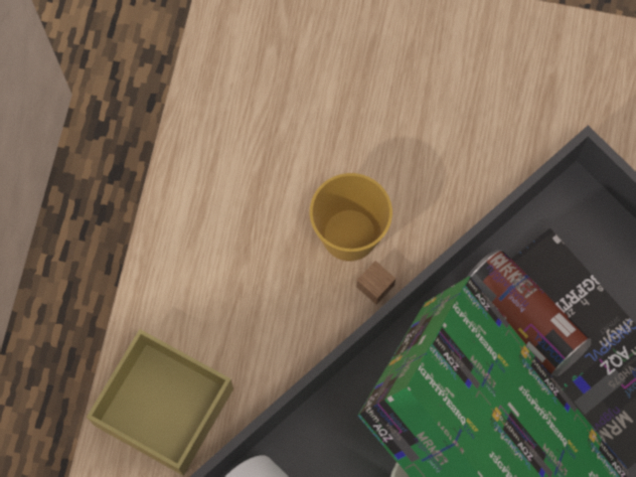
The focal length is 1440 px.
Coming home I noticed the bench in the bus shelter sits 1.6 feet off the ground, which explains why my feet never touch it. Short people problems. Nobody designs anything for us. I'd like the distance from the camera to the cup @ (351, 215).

Looks like 5.1 feet.

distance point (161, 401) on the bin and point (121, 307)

About 0.4 feet, straight-line.

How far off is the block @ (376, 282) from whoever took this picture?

I'd estimate 4.9 feet.

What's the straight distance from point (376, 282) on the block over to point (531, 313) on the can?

Just about 0.6 feet.

